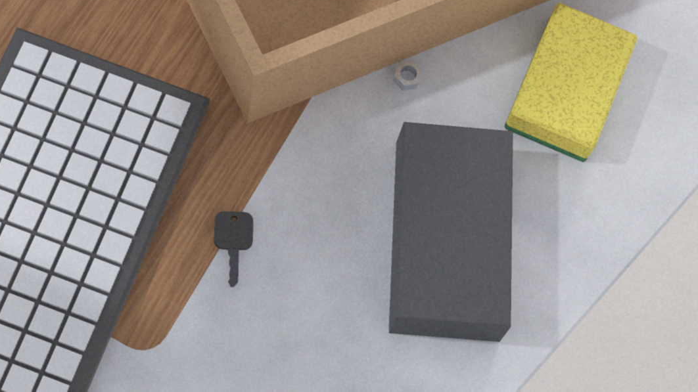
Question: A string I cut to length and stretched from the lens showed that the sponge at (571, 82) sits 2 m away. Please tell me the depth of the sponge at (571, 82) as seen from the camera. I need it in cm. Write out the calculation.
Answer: Distance from the camera: about 200.0 cm, as given
Answer: 200.0 cm
